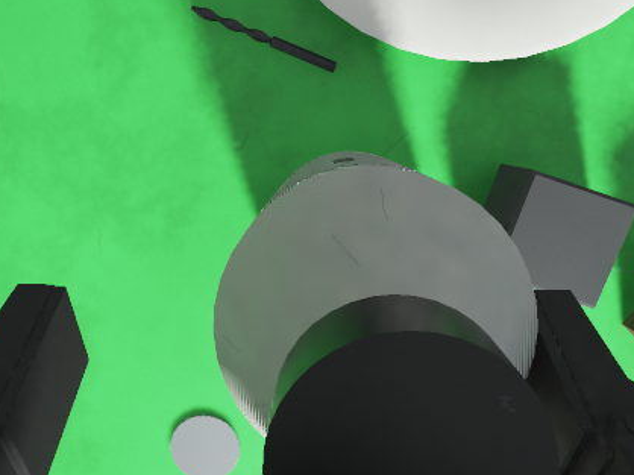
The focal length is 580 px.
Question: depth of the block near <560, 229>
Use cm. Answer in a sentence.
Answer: The camera is separated from the block near <560, 229> by 16.6 cm.

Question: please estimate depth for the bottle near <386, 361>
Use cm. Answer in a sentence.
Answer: The bottle near <386, 361> sits 5.8 cm from the camera.

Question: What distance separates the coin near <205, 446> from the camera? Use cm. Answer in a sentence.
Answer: The range from the camera to the coin near <205, 446> is 21.2 cm.

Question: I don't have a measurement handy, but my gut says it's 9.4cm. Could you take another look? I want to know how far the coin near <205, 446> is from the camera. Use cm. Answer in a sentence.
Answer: The distance from the camera to the coin near <205, 446> is 21.2 cm.

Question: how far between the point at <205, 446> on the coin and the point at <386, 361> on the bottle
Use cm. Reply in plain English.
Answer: Straight-line distance, the point at <205, 446> on the coin to the point at <386, 361> on the bottle: 17.3 cm.

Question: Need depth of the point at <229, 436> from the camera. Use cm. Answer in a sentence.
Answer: The scene depth at the point at <229, 436> is 21.1 cm.

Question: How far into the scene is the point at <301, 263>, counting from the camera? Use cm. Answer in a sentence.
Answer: The point at <301, 263> sits 8.5 cm from the camera.

